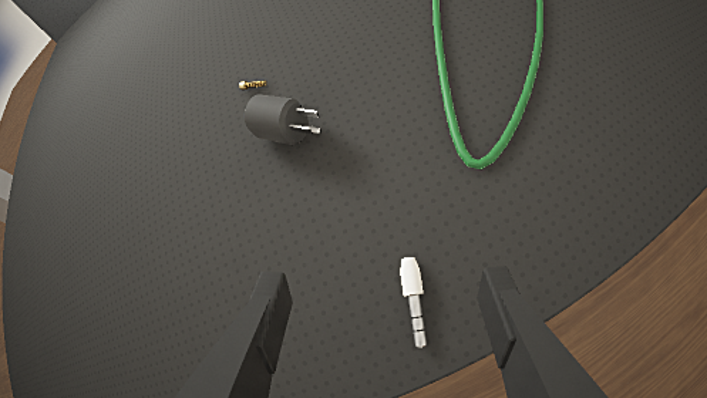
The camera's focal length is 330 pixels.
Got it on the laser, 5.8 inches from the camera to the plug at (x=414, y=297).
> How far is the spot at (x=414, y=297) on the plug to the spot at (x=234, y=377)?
It comes to 4 inches.
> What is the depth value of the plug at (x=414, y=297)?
Depth: 5.8 inches.
